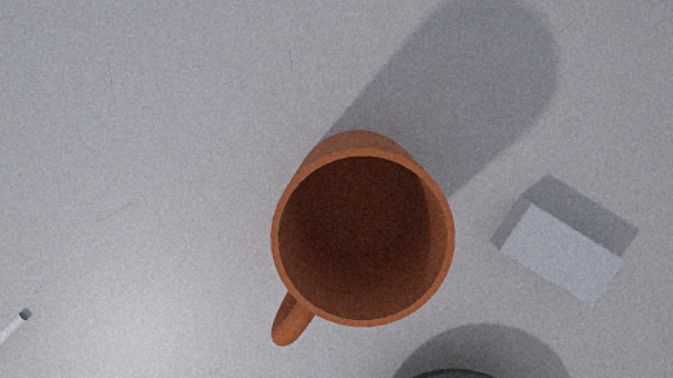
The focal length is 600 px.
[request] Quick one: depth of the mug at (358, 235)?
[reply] 34.3 cm from the camera.
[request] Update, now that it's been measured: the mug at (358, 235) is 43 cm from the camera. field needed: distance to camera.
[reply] It's 43 cm away.
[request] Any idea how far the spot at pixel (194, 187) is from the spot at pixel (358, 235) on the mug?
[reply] It comes to 12.2 cm.
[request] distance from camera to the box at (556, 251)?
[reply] 40.5 cm from the camera.
